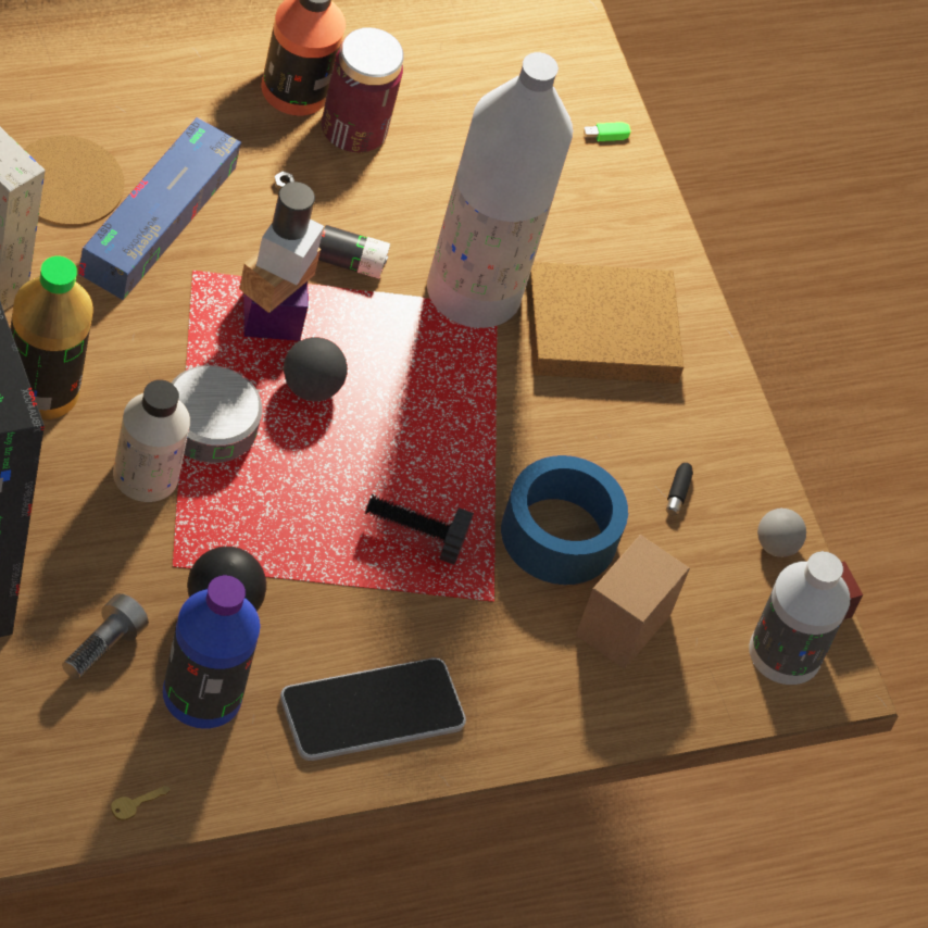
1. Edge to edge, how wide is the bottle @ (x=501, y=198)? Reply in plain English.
Roughly 0.09 m.
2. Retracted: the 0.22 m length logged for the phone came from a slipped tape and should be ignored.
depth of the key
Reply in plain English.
I'd estimate 3.1 m.
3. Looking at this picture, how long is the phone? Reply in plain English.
About 0.15 m, I think.
